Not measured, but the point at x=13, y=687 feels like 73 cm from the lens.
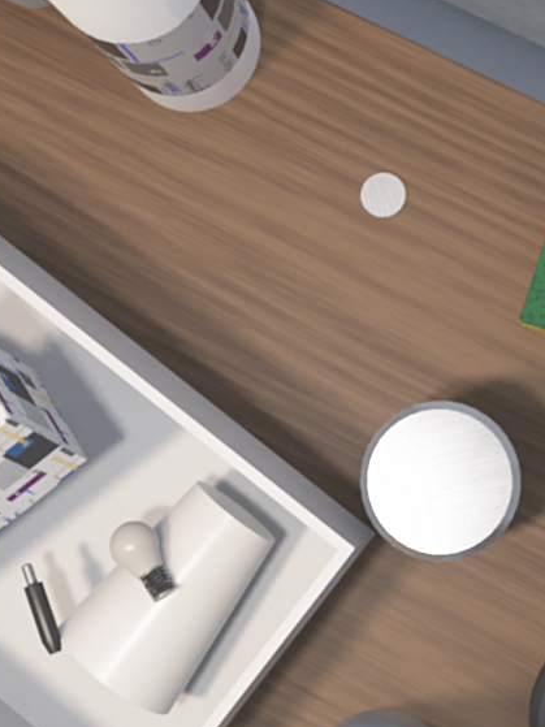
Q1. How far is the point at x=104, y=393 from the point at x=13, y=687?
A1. ~16.5 cm

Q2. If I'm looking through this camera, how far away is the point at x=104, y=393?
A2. ~86.1 cm

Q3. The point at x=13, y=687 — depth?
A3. ~86 cm

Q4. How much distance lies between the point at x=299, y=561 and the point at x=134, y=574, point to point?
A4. ~10.5 cm

